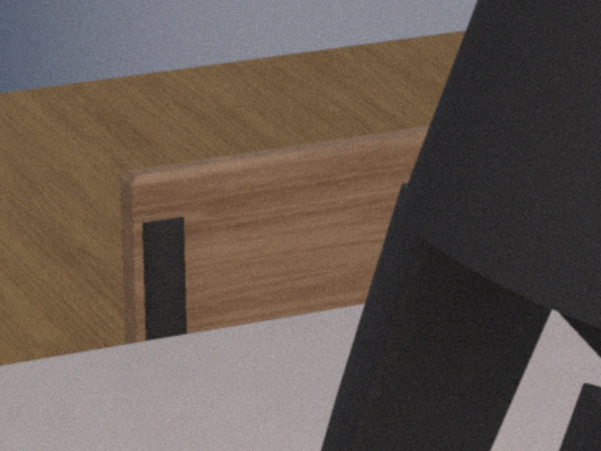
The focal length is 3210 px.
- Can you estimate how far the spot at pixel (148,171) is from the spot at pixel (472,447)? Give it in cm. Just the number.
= 152.8
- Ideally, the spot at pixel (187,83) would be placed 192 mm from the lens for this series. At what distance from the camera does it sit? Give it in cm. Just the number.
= 497.1
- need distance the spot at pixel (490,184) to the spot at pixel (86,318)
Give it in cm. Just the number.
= 363.4
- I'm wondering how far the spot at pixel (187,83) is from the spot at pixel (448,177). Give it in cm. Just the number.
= 451.9
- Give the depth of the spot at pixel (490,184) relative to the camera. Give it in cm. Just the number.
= 45.4
